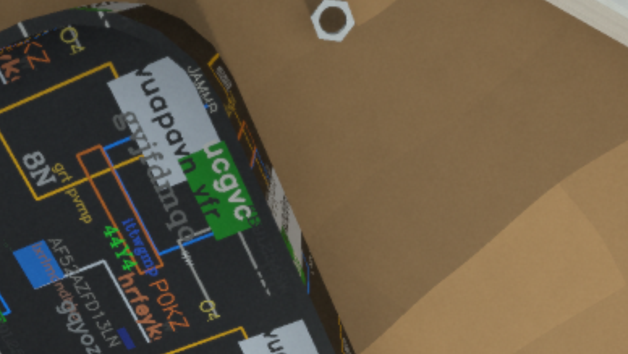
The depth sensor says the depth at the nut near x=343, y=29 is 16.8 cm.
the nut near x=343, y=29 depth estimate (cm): 16.8
